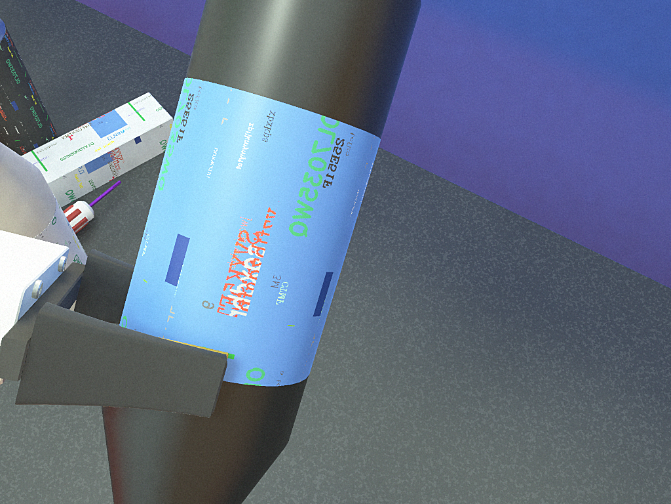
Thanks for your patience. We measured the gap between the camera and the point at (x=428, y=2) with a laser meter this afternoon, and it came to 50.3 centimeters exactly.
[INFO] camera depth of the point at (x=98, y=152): 45.8 centimeters
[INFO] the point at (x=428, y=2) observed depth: 50.3 centimeters
